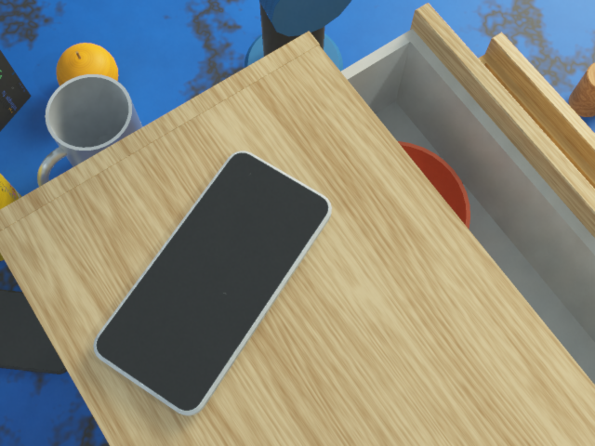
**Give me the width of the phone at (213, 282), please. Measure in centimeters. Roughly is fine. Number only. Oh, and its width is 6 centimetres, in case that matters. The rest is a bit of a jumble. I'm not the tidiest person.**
6

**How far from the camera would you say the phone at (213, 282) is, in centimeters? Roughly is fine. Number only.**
35

